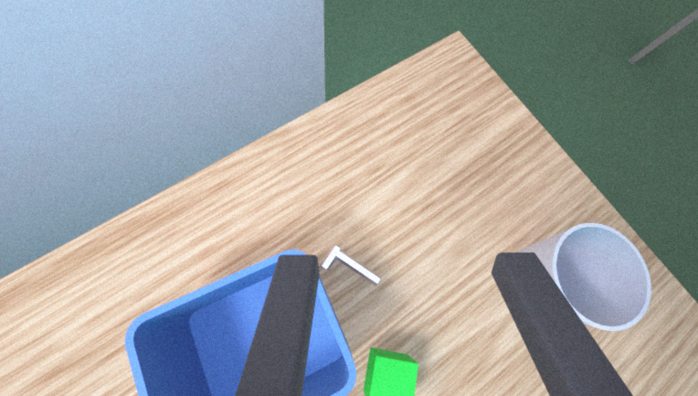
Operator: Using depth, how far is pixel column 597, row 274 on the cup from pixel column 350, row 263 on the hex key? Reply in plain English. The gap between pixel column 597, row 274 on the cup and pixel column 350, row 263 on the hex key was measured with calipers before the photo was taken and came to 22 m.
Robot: Roughly 22.1 cm. The 22 m figure must have the wrong number or unit.
